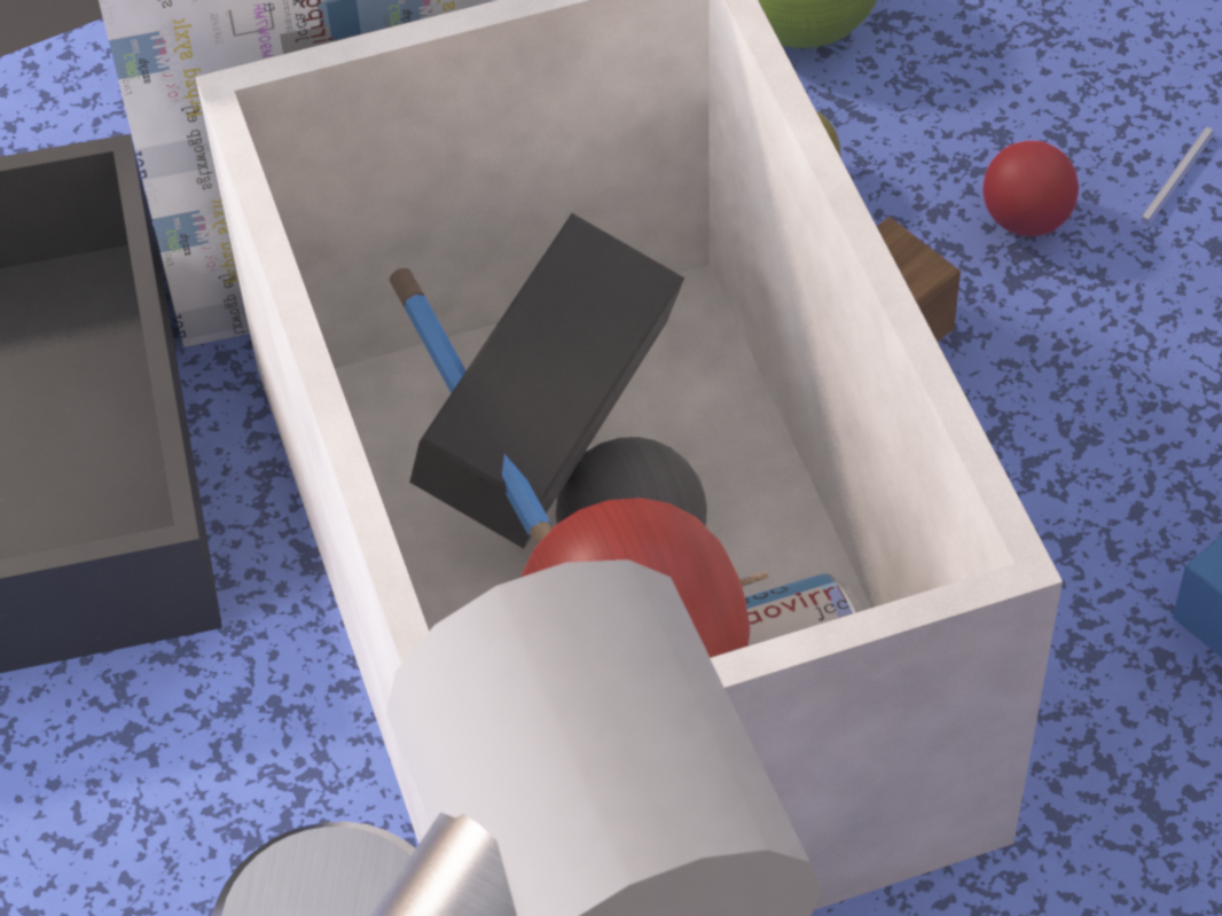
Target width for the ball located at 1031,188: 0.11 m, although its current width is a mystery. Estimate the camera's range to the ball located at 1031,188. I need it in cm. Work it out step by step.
Real size ≈ 3.9 cm
Edge pixels: (982, 188), (1078, 188)
Size in the image = 1078 − 982 = 96 px
Focal length ≈ 2780 px
Depth = focal length × real size ÷ size in the image = 2780 × 3.9 ÷ 96 = 112.9 cm
